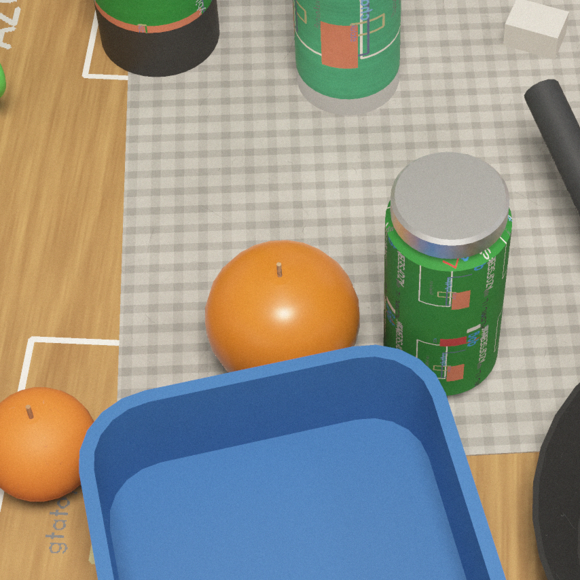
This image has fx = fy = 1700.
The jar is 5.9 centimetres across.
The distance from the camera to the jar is 79.4 centimetres.
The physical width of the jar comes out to 5.9 centimetres.
